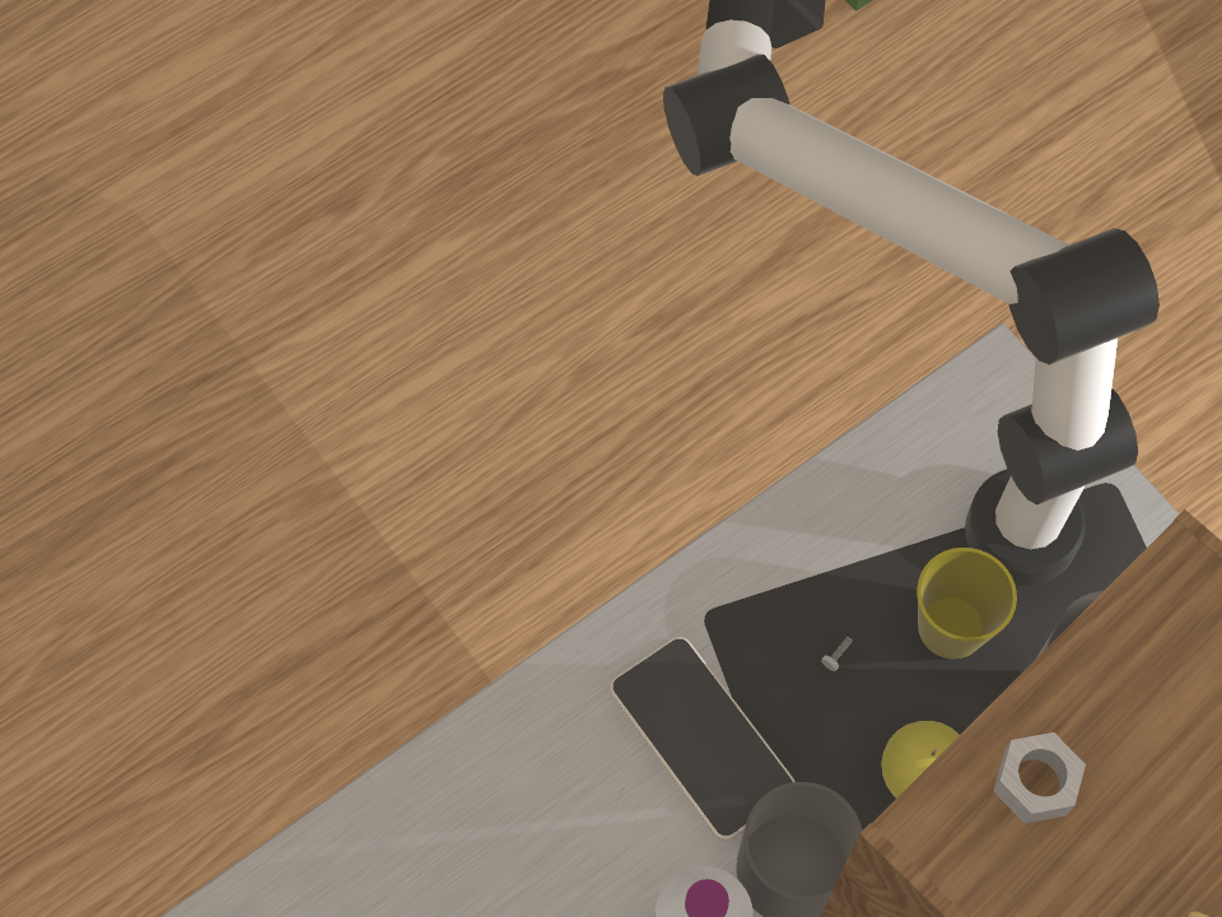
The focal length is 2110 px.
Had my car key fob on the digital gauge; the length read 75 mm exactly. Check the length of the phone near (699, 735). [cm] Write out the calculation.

Depth ≈ 164.9 cm
Edge pixels: (642, 658), (752, 805)
Apparent size = √((752 − 642)² + (805 − 658)²) = 184 px
Physical size = depth × apparent size / focal length = 164.9 × 184 / 2110 = 14.4 cm
